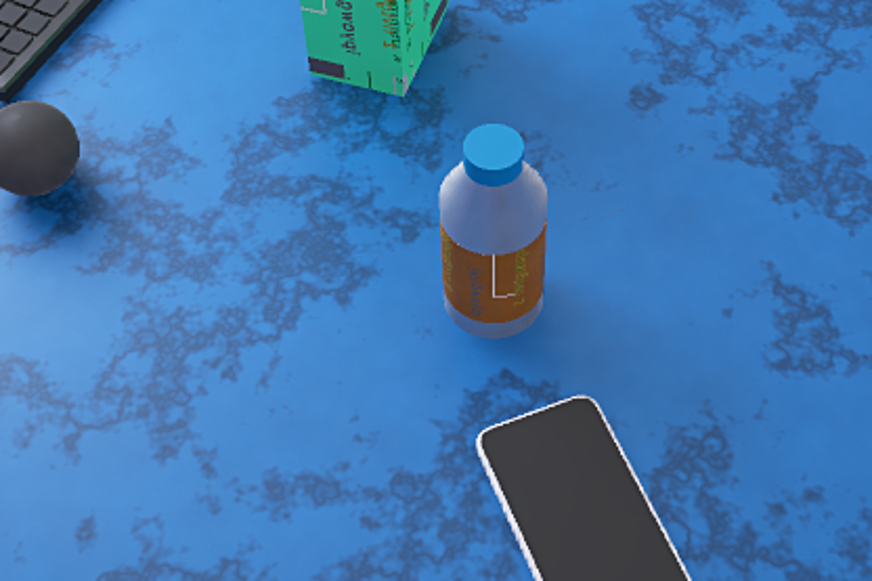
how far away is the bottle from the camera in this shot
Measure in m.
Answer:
0.724 metres or so.
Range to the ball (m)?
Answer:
0.828 metres from the camera.
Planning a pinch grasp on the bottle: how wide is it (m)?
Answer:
About 0.053 metres.
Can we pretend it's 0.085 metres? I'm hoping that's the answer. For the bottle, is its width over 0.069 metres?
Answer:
no
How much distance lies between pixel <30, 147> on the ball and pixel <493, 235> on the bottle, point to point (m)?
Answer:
I'd say 0.284 metres.
